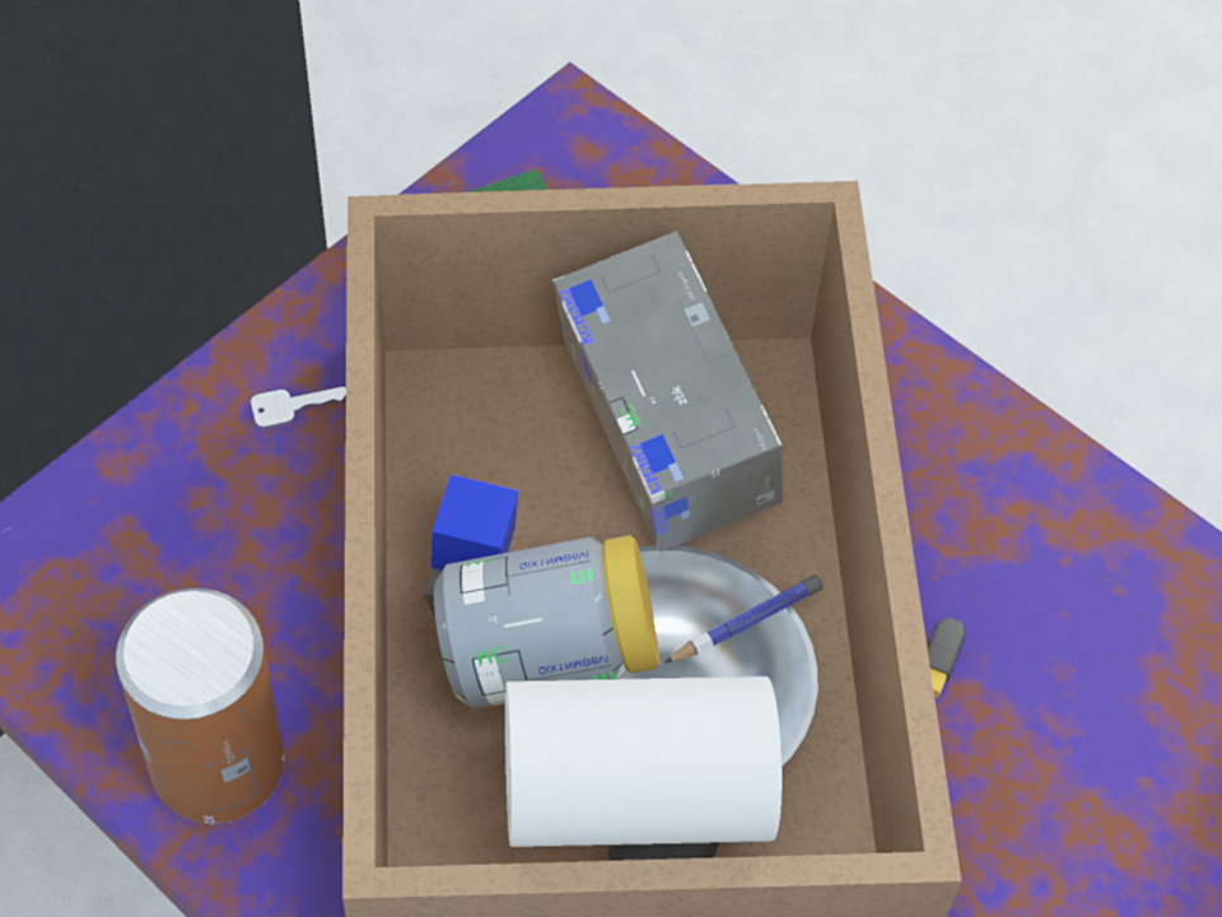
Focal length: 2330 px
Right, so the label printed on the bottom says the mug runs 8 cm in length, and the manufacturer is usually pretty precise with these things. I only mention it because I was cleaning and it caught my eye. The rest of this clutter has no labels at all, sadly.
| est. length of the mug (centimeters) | 8 |
